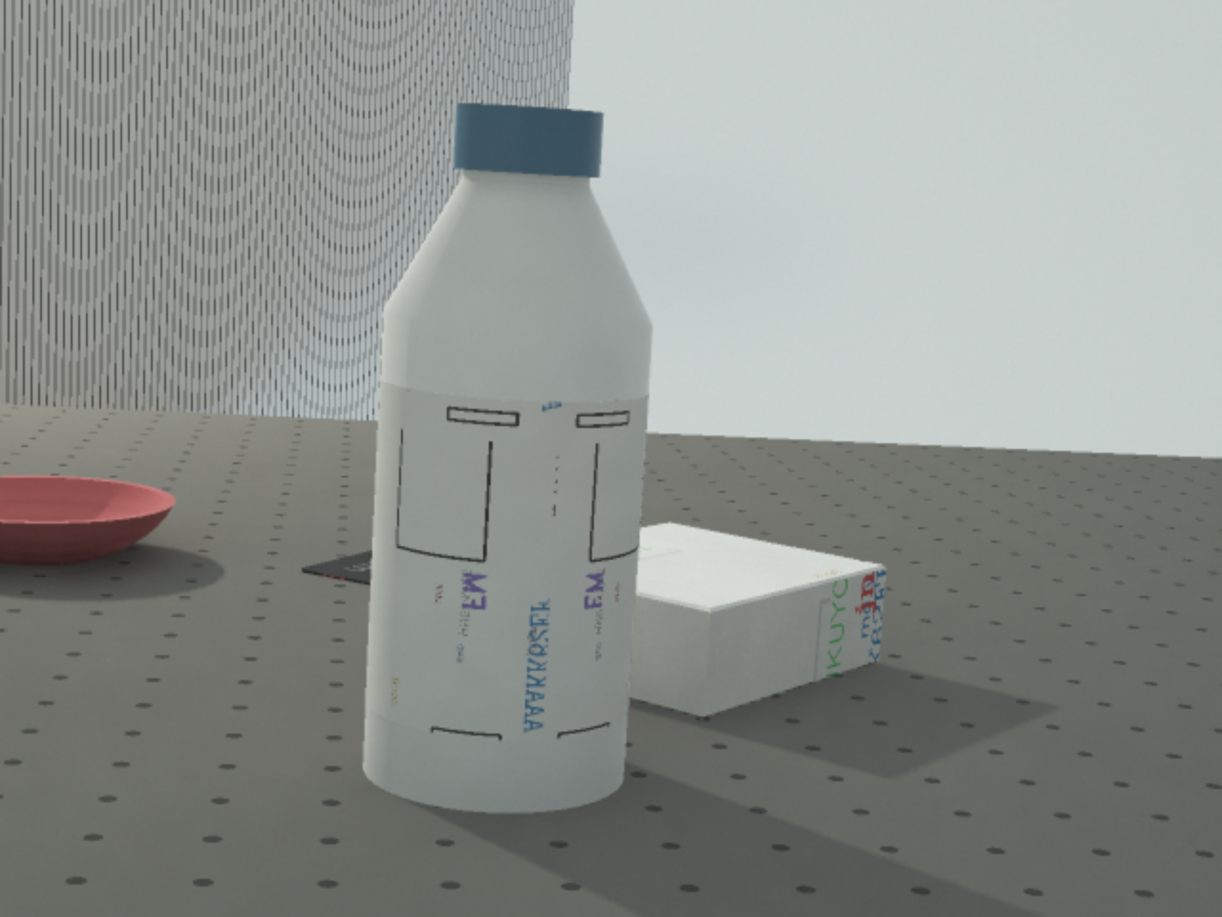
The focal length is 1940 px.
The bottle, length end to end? 13.9 cm
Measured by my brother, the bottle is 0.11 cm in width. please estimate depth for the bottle 37.7 cm
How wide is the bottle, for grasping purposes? 0.11 cm can't be right. It looks like about 5.4 cm.
